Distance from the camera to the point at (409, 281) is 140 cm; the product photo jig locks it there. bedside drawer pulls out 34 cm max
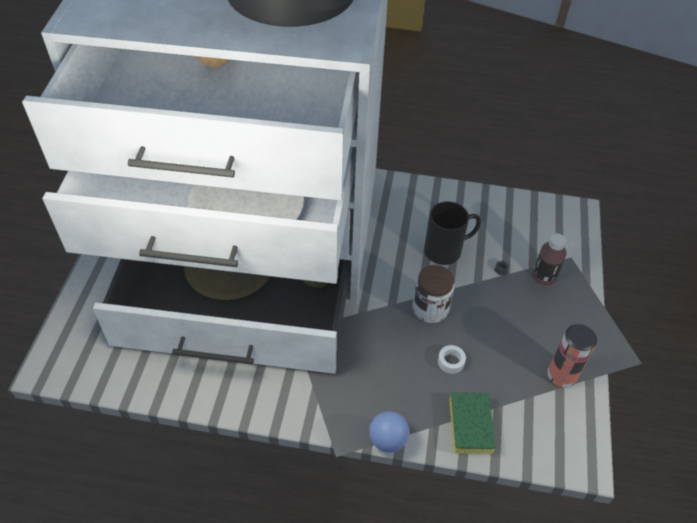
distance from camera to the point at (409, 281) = 140 cm
